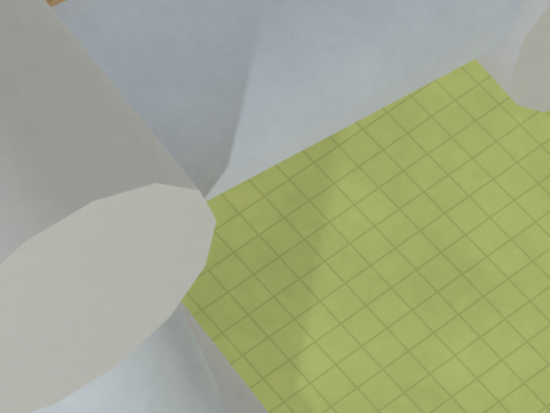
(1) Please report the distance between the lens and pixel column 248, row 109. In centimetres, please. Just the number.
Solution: 81.7
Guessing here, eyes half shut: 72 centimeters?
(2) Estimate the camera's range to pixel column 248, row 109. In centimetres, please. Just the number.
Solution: 81.7
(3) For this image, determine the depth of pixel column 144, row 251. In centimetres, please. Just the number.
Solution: 76.3
